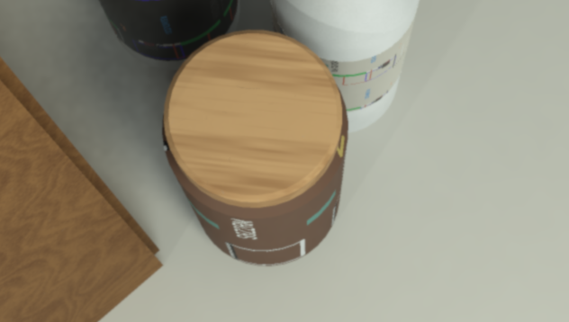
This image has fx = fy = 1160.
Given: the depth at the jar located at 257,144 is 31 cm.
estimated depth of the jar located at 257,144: 31 cm.
